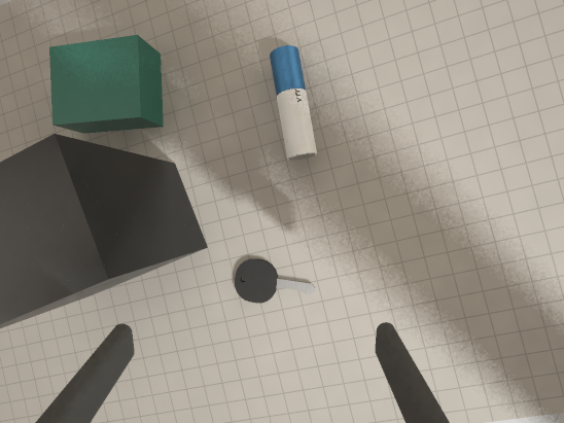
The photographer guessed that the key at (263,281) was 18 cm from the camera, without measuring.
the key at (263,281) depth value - 21.5 cm.
